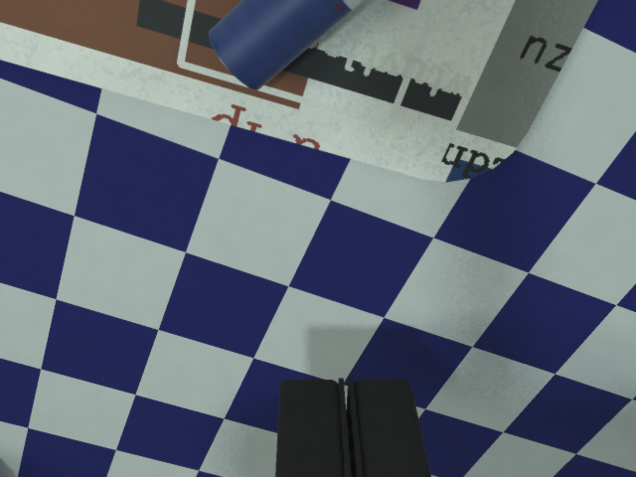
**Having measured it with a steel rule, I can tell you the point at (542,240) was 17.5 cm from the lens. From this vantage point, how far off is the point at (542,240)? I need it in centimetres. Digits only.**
17.5

